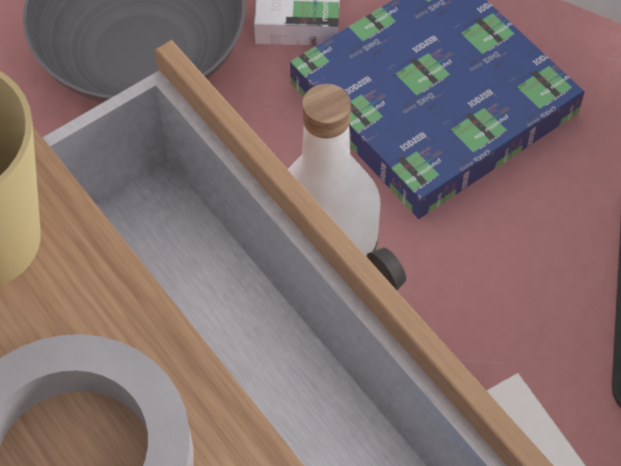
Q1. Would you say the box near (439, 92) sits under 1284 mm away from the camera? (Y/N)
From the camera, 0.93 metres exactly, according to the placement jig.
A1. Y.

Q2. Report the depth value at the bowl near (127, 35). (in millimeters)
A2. The camera is 985 mm from the bowl near (127, 35).

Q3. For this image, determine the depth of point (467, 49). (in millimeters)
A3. The camera is 949 mm from point (467, 49).

